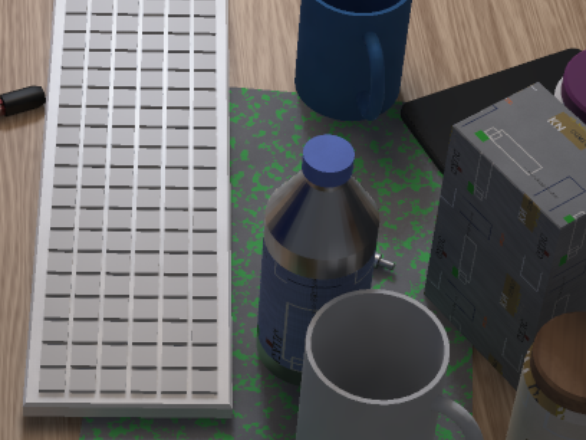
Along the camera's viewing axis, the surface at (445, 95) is 55.6 inches out.
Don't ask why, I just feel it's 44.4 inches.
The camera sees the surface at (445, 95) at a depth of 55.6 inches.
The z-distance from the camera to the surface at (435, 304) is 50.9 inches.
